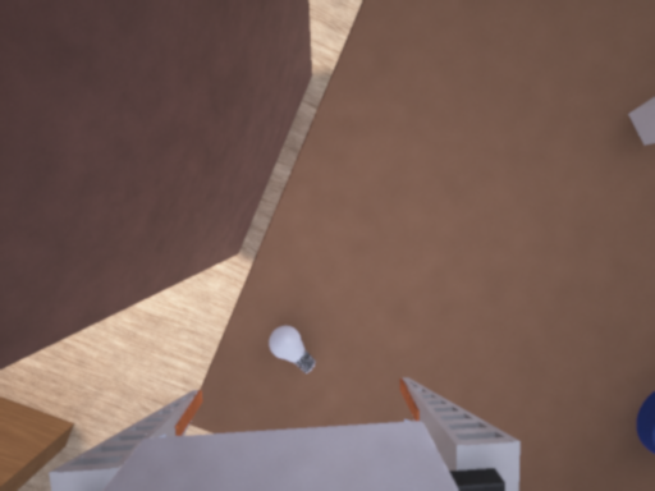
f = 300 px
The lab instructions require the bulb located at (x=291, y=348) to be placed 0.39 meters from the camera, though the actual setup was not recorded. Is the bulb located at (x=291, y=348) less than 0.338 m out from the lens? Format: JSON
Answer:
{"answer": true}
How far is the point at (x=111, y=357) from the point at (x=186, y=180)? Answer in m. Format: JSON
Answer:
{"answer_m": 1.11}
